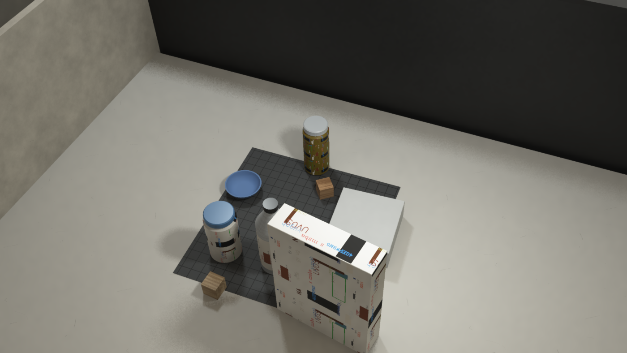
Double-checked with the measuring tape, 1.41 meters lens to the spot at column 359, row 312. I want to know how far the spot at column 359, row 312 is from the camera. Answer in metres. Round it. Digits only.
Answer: 1.41
